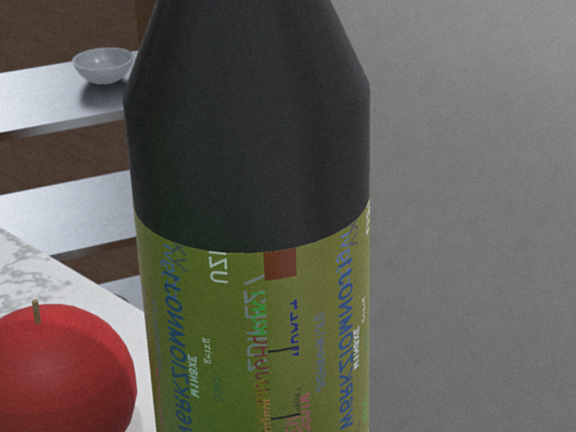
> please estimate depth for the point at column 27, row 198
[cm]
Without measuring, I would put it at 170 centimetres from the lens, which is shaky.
160.7 cm
